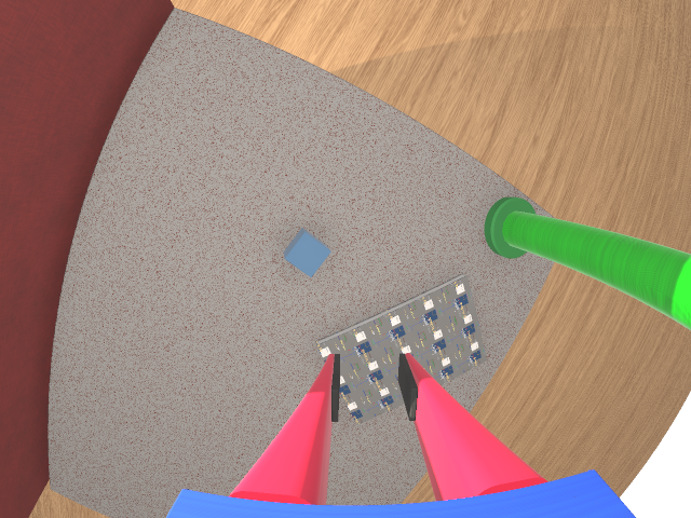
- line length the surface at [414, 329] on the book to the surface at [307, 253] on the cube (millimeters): 191
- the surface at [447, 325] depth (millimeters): 491
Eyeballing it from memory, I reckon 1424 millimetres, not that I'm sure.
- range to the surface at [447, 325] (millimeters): 491
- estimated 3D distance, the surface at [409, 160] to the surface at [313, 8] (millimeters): 1067
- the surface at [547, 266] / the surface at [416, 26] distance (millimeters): 1147
